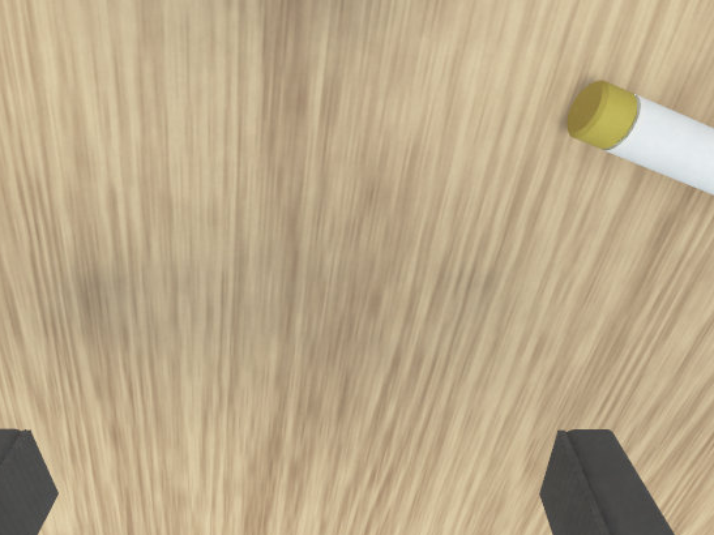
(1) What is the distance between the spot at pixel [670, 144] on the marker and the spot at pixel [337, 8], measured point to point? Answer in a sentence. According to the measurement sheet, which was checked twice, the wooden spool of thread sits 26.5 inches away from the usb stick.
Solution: Measured point to point, the spot at pixel [670, 144] on the marker and the spot at pixel [337, 8] are 3.2 inches apart.
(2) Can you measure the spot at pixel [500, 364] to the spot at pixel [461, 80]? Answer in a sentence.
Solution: The vector from the spot at pixel [500, 364] to the spot at pixel [461, 80] has a length of 3.7 inches.
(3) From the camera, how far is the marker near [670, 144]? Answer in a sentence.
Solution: In camera coordinates, the marker near [670, 144] has a depth of 4.8 inches.
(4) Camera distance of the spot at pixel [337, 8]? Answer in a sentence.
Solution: In camera coordinates, the spot at pixel [337, 8] has a depth of 4.7 inches.
